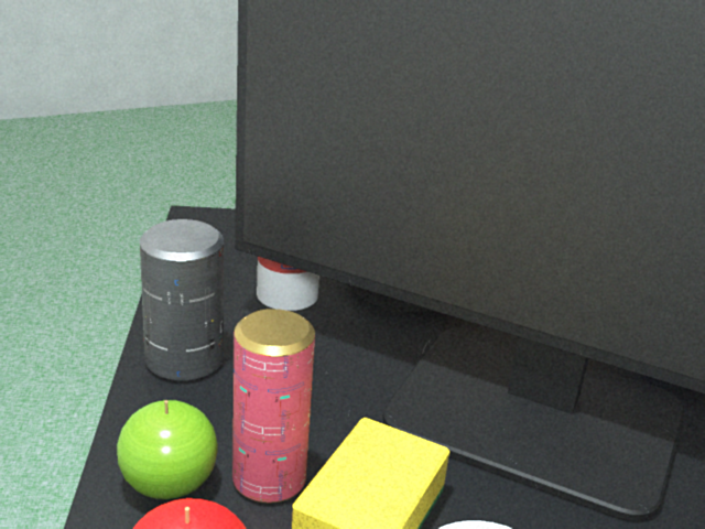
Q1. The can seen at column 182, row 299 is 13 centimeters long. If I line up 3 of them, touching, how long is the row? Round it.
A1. 39 centimeters

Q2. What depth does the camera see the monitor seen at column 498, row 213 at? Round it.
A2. ~68 centimeters

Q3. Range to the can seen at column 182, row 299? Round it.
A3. ~71 centimeters

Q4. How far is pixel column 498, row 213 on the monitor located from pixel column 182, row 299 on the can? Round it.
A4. ~25 centimeters

